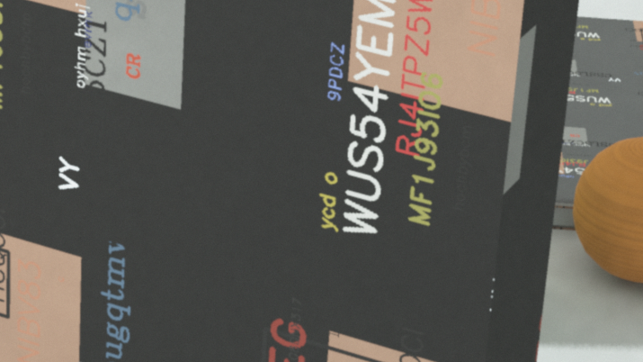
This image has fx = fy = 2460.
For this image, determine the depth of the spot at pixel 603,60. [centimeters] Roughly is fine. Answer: 127 cm
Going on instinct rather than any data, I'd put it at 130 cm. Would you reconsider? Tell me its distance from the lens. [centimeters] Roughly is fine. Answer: 127 cm
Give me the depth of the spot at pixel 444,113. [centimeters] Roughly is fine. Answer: 78 cm
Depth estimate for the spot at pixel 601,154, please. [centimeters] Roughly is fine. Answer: 107 cm
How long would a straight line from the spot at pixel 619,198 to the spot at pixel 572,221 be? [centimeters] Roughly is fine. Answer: 8 cm
